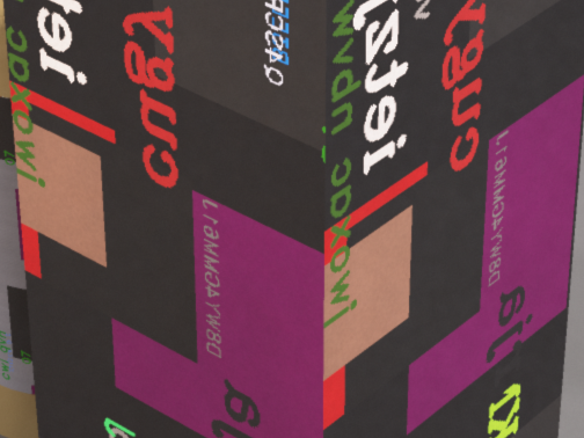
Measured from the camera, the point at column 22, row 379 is 20.4 inches away.
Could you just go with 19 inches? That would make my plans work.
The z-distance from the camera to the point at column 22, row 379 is 20.4 inches.
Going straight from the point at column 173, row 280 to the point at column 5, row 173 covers 4.4 inches.
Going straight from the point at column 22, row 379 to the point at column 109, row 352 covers 4.6 inches.
